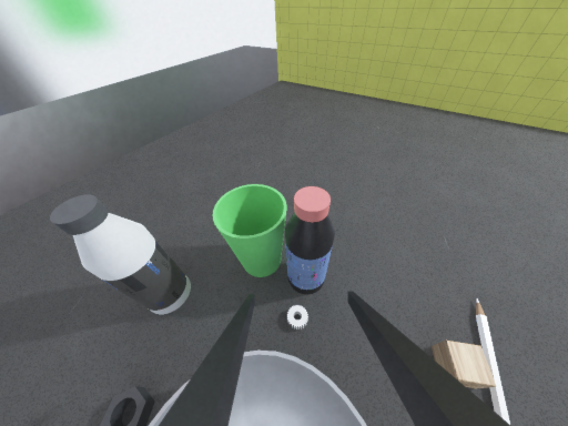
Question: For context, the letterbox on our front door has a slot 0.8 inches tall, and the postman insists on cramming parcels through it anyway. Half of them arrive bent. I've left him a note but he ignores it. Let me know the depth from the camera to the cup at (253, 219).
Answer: 11.1 inches

